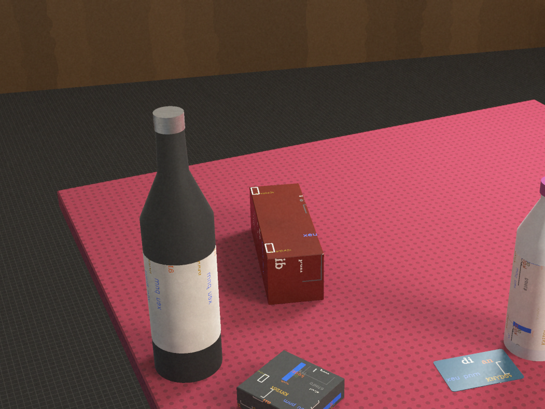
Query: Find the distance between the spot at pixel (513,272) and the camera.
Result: Somewhere near 98.4 cm.
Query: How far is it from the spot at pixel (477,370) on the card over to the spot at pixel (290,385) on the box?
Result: Looks like 21.5 cm.
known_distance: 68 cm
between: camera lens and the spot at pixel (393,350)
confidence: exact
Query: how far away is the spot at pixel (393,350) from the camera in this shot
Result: The camera is 68 cm from the spot at pixel (393,350).
